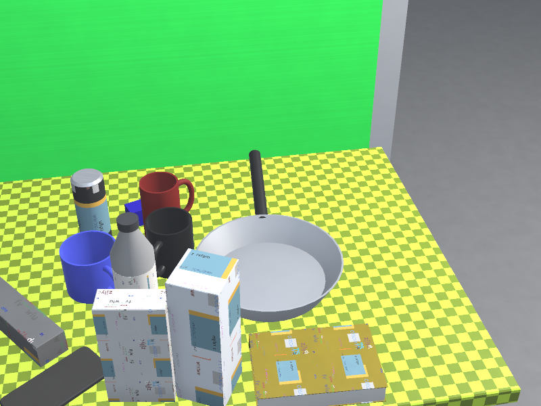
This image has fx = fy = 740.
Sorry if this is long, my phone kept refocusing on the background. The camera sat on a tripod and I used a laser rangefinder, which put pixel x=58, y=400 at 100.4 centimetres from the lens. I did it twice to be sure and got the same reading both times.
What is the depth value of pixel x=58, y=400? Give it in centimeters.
100.4

